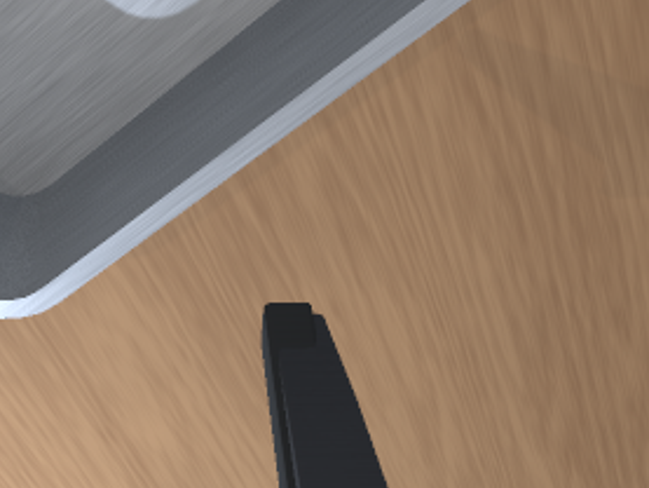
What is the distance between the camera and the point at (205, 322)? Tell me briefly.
Maybe 413 millimetres.

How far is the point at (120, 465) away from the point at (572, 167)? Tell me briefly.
Straight line: 219 millimetres.

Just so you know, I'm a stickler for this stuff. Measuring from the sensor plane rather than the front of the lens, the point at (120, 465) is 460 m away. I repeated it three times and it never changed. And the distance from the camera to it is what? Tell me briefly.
Roughly 465 millimetres. The 460 m figure must have the wrong number or unit.

